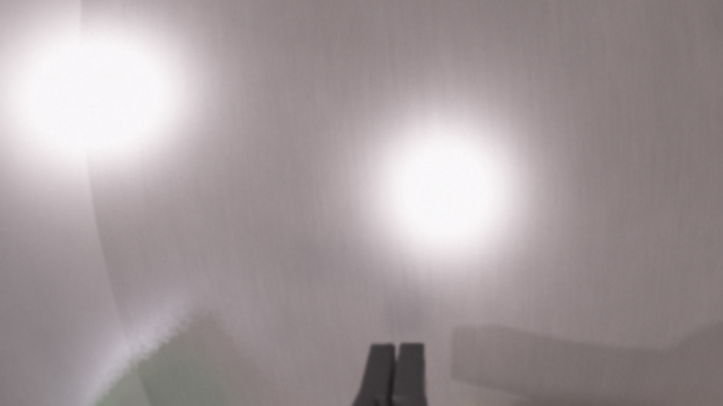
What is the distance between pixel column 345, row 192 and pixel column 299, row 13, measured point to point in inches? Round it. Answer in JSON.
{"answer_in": 2}
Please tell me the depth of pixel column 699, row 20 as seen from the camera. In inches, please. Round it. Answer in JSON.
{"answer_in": 4}
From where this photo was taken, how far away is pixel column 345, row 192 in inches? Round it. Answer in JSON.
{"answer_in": 5}
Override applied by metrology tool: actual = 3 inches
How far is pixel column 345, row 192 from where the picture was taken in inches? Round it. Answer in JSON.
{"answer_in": 3}
